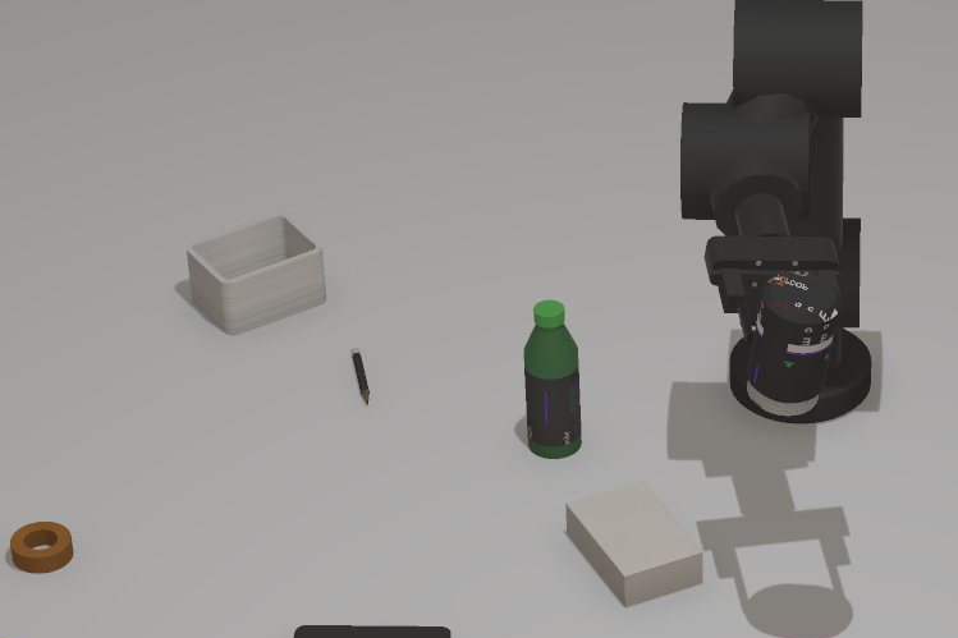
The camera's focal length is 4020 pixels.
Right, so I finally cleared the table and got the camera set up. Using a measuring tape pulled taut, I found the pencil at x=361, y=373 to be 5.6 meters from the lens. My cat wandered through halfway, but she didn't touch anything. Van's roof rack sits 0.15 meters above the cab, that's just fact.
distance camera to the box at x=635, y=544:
5.22 meters.
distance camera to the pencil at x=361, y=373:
5.6 meters.
